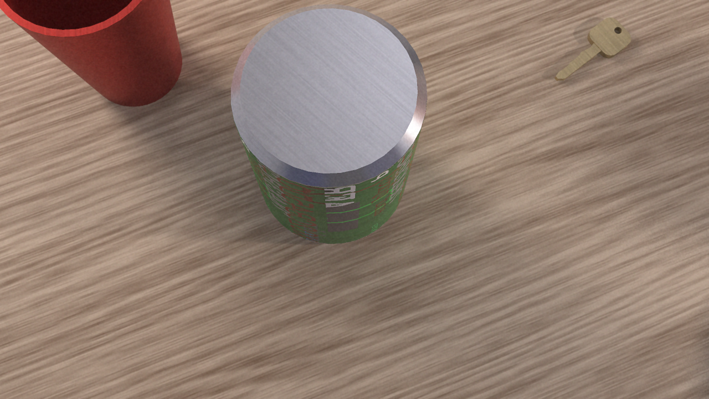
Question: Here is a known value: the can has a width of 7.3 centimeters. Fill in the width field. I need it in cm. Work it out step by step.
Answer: Physical size ≈ 7.3 cm (your figure)
There's nothing to calculate: the width is 7.3 cm.
